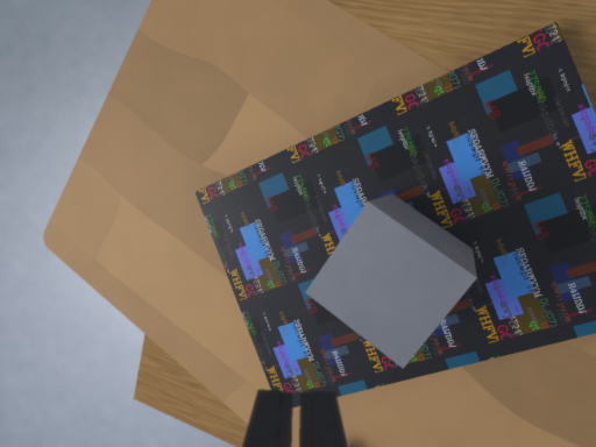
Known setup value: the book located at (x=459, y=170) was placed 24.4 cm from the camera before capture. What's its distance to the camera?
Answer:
Depth: 24.4 cm.
